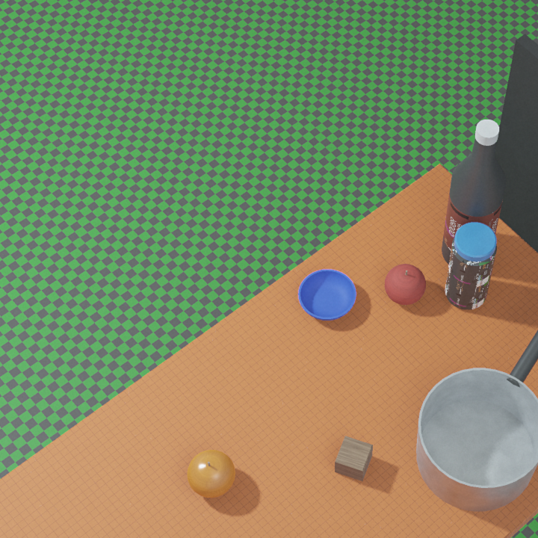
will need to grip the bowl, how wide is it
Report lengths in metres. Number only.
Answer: 0.08
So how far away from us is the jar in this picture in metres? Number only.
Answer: 1.66
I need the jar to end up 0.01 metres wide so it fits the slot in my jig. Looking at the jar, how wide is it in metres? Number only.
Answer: 0.06
